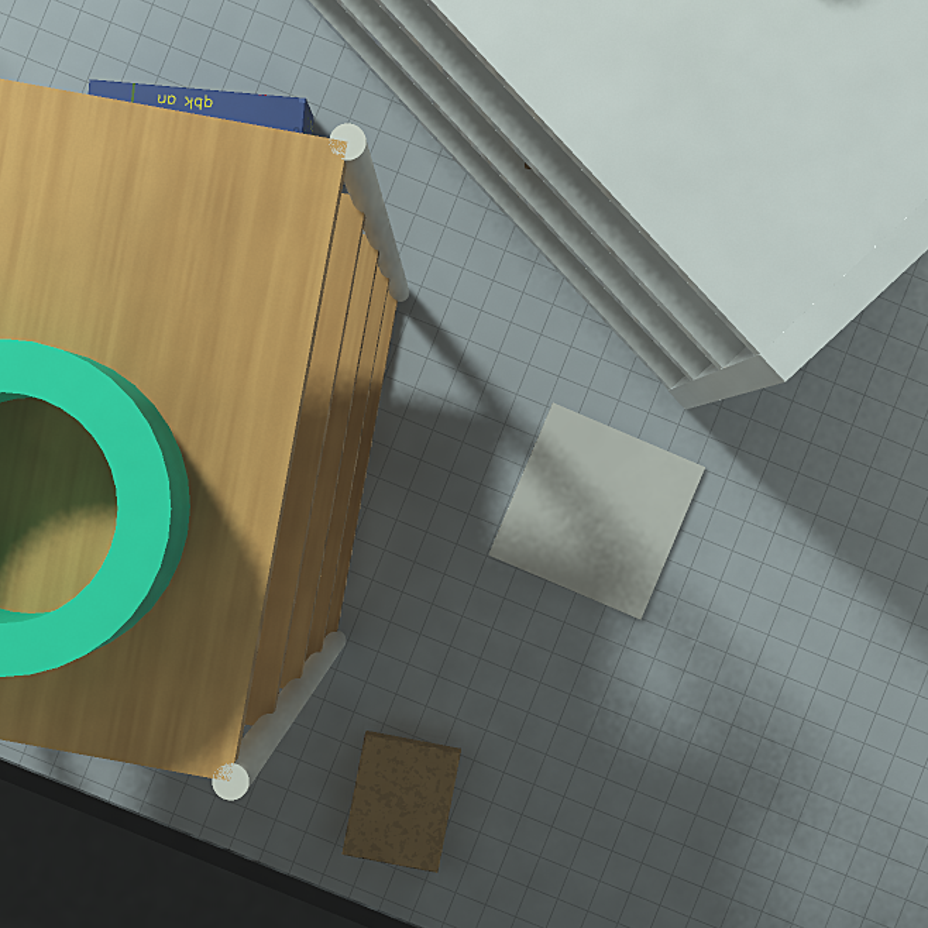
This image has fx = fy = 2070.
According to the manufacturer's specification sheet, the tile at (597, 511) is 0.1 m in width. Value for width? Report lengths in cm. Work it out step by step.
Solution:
True size = 10.0 cm (your figure)
Answer: 10.0 cm
